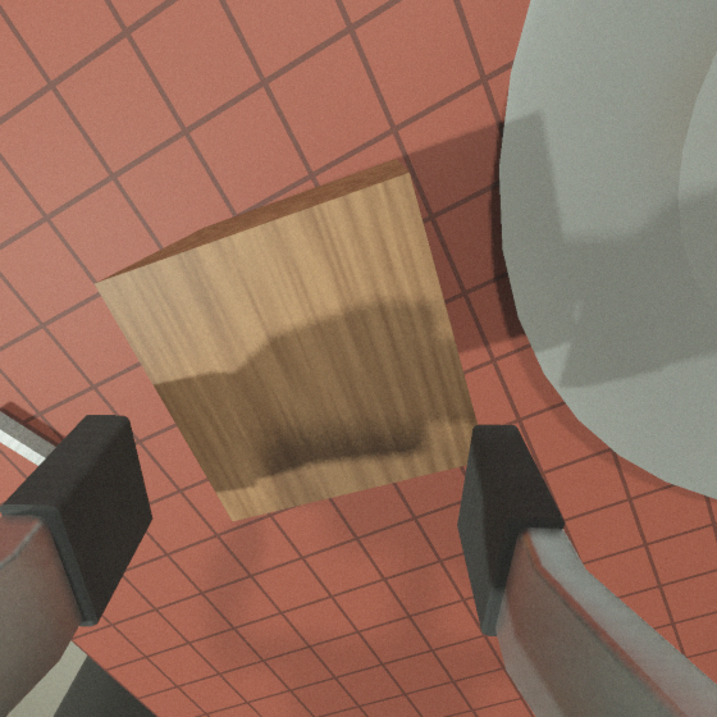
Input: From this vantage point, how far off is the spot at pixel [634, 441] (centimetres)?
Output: 14.4 cm
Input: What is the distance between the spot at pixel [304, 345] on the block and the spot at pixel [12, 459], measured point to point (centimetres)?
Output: 15.1 cm
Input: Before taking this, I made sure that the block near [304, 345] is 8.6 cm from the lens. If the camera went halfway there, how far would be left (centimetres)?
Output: 4.3 cm
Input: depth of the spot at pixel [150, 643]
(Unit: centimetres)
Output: 21.4 cm
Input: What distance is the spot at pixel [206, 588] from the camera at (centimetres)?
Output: 19.8 cm
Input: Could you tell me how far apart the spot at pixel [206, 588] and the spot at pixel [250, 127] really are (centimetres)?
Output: 17.7 cm
